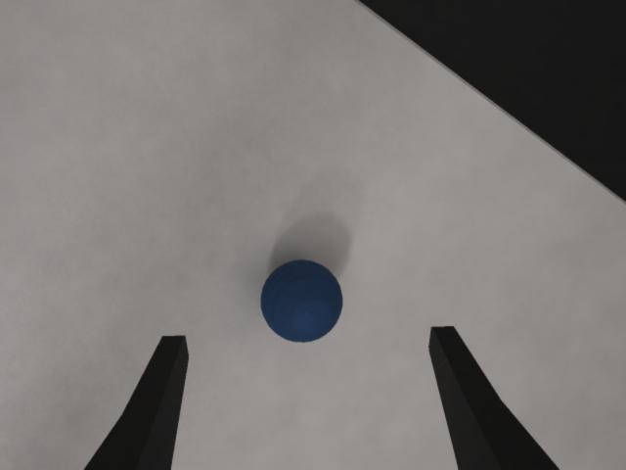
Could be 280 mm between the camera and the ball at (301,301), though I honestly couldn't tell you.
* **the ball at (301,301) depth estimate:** 249 mm
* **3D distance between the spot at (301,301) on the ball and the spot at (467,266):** 118 mm
